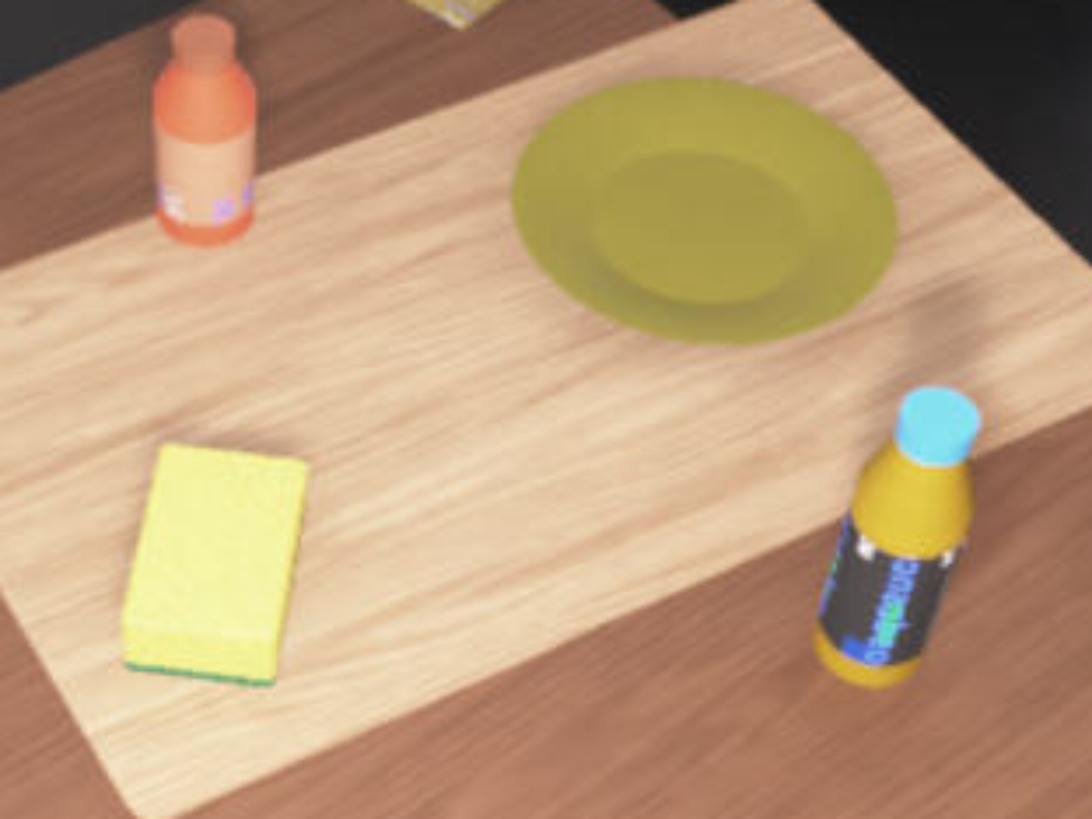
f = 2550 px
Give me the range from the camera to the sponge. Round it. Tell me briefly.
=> Somewhere near 110 cm.
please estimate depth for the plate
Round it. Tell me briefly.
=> The plate sits about 129 cm away.
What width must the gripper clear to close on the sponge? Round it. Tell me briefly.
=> That'd be about 7 cm.
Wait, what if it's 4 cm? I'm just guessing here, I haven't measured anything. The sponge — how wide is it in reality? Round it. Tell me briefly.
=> 7 cm
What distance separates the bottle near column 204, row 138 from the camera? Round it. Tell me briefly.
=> 122 cm or so.
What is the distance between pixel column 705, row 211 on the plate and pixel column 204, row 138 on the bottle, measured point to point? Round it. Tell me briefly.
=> roughly 26 cm
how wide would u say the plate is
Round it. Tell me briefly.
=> About 19 cm.
